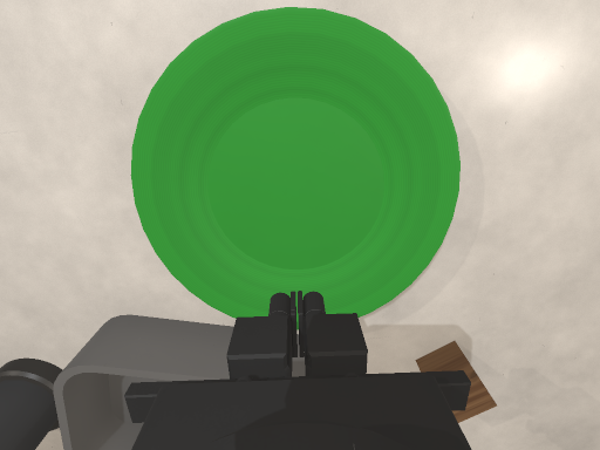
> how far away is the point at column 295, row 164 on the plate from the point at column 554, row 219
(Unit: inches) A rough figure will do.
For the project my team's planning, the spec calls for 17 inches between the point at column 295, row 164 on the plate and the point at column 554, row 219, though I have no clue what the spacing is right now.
The 3D distance between the point at column 295, row 164 on the plate and the point at column 554, row 219 comes to 9 inches.
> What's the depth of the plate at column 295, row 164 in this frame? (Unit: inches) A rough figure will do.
The camera is separated from the plate at column 295, row 164 by 10 inches.
